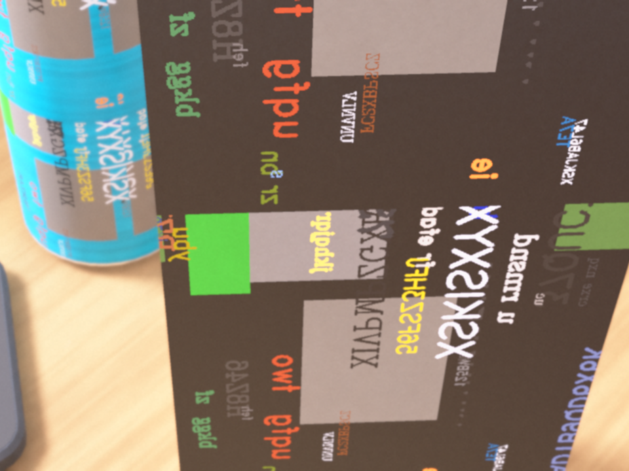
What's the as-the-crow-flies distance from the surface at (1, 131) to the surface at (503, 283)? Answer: Approx. 26.6 cm
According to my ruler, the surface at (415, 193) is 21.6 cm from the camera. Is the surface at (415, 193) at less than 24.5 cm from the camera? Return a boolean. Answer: True
